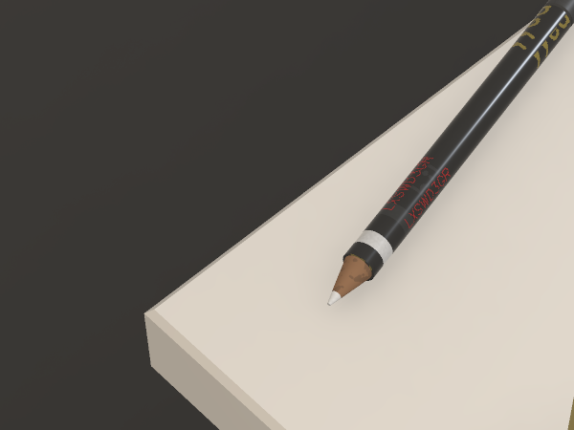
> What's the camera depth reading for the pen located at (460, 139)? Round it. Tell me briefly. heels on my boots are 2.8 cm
About 55 cm from the camera.
